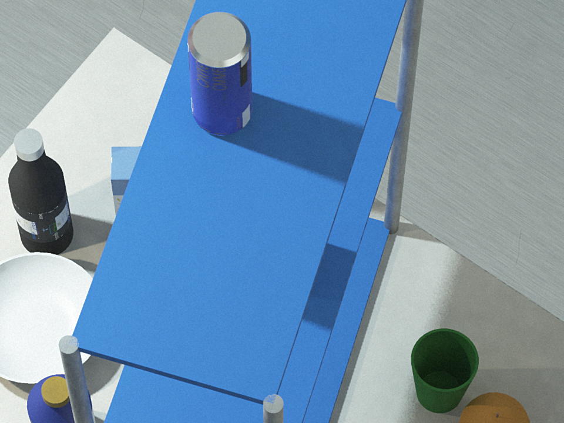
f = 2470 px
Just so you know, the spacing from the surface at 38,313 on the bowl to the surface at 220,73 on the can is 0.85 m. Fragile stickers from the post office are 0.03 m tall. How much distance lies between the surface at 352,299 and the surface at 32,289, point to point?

0.41 m

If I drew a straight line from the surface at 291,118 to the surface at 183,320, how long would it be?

0.25 m

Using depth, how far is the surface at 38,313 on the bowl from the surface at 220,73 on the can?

0.85 m

